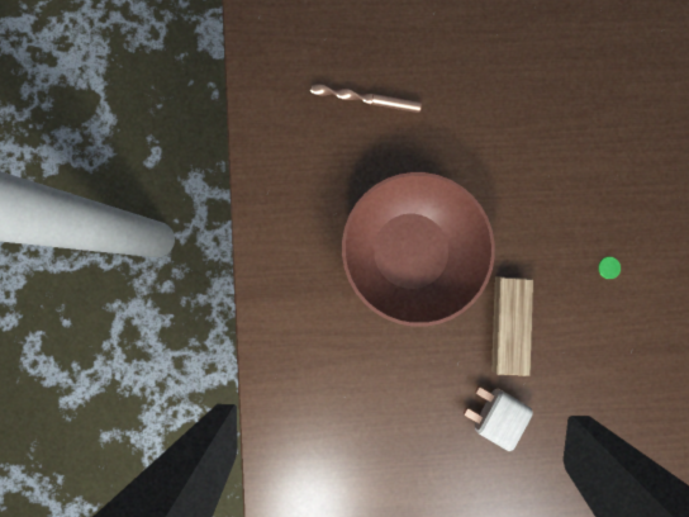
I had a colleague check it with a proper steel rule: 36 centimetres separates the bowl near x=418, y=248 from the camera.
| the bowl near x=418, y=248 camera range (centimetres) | 36 |
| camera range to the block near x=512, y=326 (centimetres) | 34.9 |
